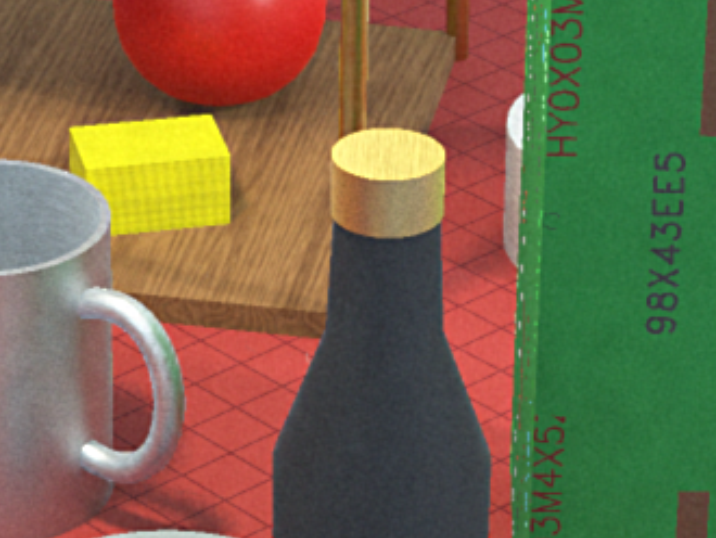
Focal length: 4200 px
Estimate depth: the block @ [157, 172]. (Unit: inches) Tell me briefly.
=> Along the camera's viewing axis, the block @ [157, 172] is 60 inches out.
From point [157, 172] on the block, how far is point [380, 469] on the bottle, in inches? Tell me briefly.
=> Going straight from point [157, 172] on the block to point [380, 469] on the bottle covers 16.4 inches.
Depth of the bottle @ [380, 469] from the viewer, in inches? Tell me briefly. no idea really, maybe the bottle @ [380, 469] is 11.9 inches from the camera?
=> Seen from the camera, the bottle @ [380, 469] lies at a depth of 44.3 inches.
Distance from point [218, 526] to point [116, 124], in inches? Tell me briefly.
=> The segment joining point [116, 124] and point [218, 526] has a length of 8.7 inches.
